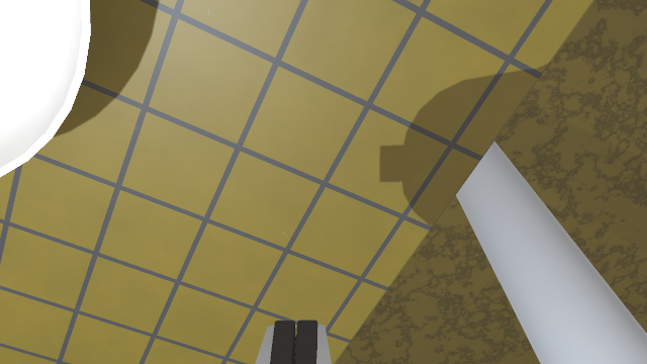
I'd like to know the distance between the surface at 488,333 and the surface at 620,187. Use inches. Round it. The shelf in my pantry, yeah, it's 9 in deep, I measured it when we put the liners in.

around 25 in

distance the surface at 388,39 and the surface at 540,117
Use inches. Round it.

around 46 in

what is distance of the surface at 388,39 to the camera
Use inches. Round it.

around 9 in

